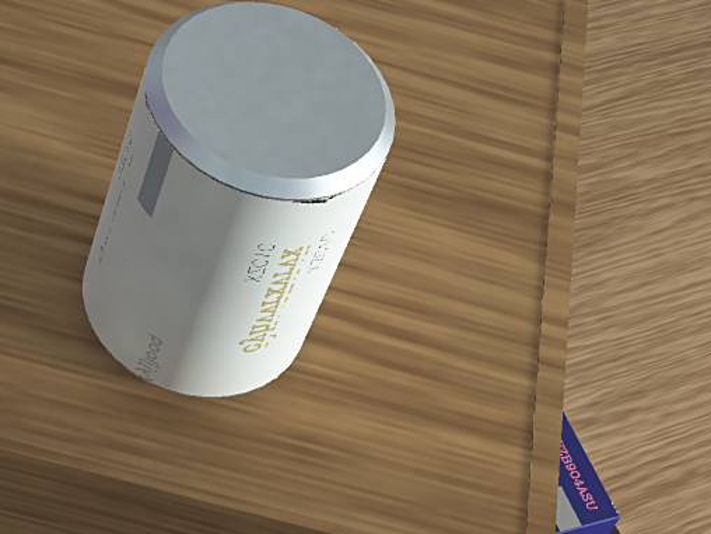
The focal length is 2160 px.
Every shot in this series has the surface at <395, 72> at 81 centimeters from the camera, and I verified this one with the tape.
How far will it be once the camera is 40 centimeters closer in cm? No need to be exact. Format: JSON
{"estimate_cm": 41}
